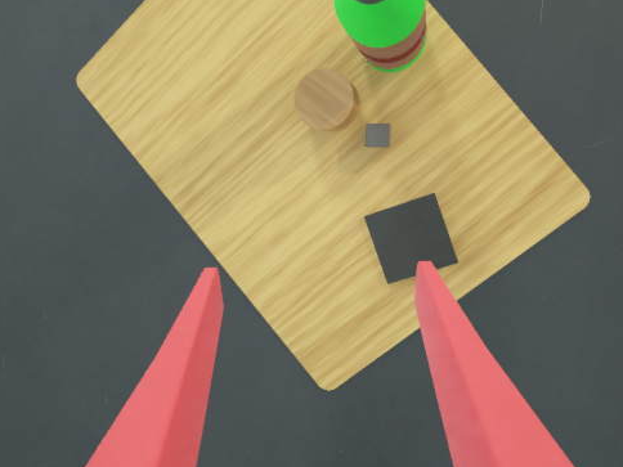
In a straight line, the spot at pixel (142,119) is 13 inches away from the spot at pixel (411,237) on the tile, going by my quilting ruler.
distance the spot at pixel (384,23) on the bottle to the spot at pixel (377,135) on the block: 6.3 inches
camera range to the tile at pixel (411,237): 22.5 inches
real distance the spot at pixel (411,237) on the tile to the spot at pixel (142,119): 13 inches
